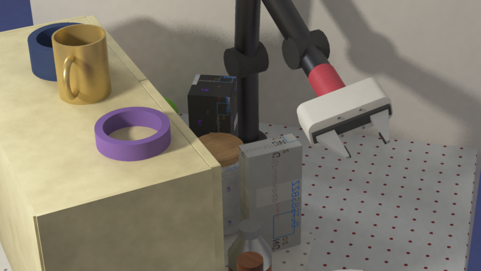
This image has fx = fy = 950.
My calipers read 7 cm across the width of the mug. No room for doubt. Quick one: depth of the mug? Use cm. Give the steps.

True size = 7.0 cm (from the question)
Edges: (55, 67), (108, 61)
Apparent size = √((108 - 55)² + (67 - 61)²) = 53 px
Depth = focal length × true size / apparent size = 950 × 7.0 / 53 = 125.5 cm
